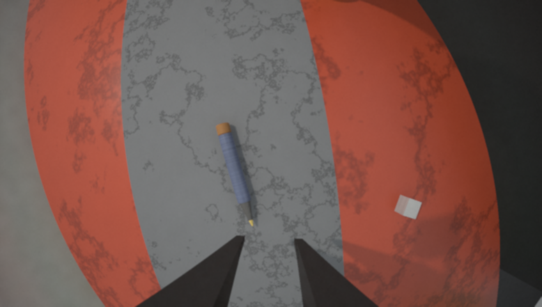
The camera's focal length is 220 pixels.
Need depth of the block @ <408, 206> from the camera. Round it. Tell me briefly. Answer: The camera is separated from the block @ <408, 206> by 22 cm.
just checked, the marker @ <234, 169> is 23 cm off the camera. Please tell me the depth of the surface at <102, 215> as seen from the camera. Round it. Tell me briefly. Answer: The surface at <102, 215> sits 25 cm from the camera.
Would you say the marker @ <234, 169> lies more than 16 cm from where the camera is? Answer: Yep
